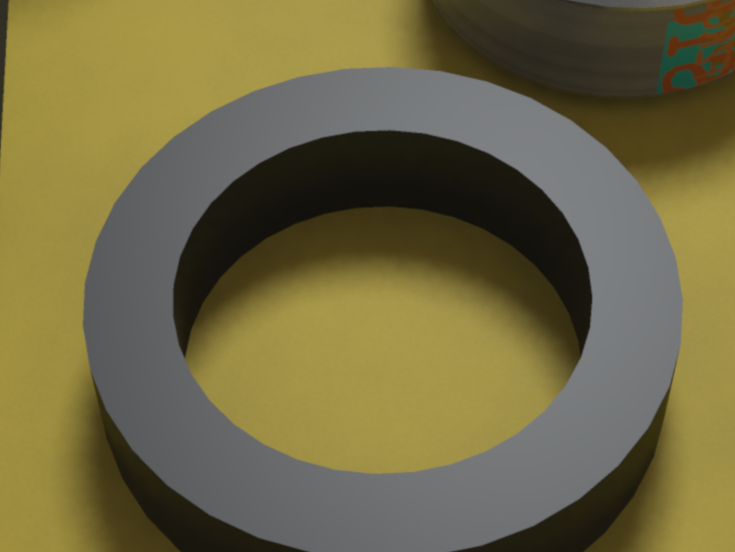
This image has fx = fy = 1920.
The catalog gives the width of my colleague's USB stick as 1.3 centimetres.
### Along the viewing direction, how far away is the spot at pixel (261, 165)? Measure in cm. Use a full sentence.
Relative to the camera, the spot at pixel (261, 165) sits at a depth of 37 centimetres.

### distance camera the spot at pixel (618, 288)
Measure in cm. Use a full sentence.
Seen from the camera, the spot at pixel (618, 288) lies at a depth of 35 centimetres.

